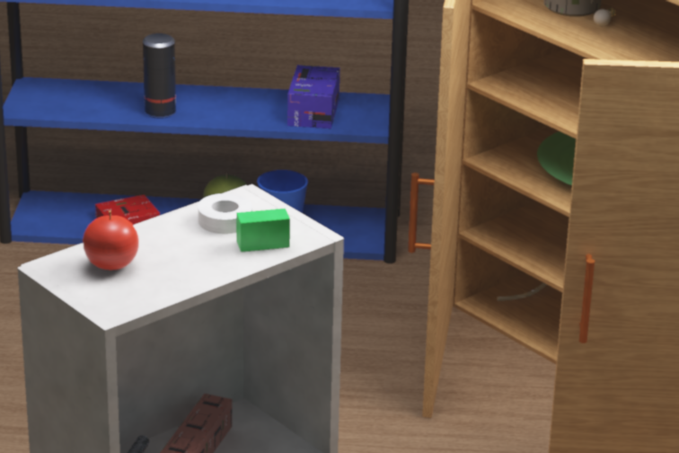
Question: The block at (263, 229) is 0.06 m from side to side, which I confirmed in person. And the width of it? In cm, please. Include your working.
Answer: Actual size = 6.0 cm (given)
No estimate is needed, so the answer is 6.0 cm.
